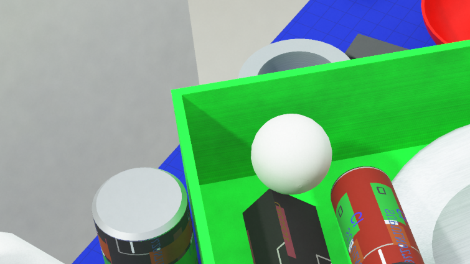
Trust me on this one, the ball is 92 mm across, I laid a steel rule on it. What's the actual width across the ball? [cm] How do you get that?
Actual size ≈ 9.2 cm (from the question)
Answer: 9.2 cm
